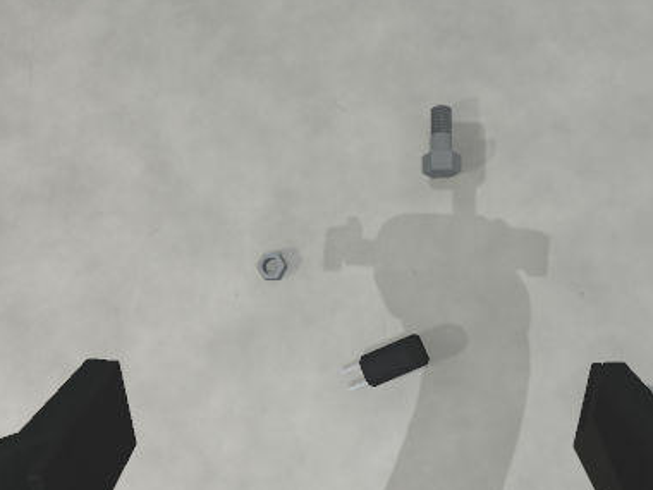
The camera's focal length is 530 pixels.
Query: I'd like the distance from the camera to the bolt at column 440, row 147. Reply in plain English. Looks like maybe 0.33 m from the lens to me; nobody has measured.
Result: About 0.383 m.
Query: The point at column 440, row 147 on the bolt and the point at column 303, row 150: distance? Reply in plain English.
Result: Estimated: 0.109 m.
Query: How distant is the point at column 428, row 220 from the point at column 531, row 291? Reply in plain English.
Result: approx 0.09 m
